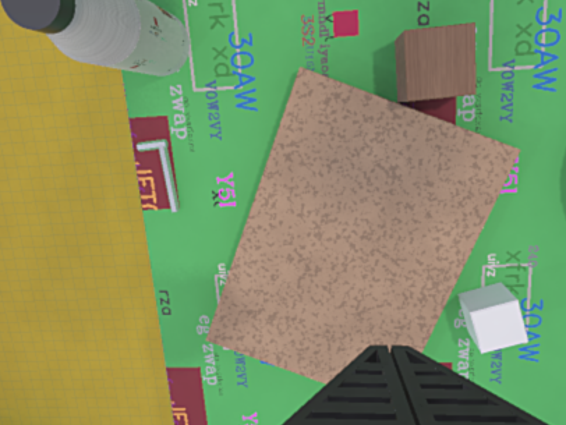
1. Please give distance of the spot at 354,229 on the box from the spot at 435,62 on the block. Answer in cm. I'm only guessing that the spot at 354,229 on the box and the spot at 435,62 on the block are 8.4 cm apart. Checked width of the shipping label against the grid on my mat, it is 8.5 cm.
14.4 cm
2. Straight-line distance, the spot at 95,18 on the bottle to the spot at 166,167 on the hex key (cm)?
16 cm
